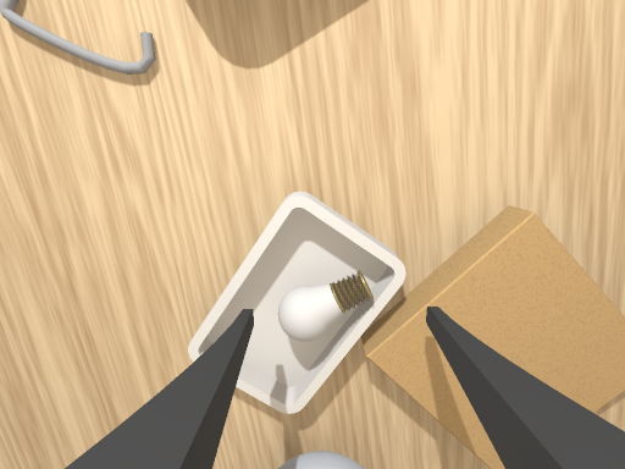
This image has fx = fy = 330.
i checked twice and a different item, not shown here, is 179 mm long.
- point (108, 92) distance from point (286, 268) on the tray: 126 mm
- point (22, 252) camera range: 186 mm
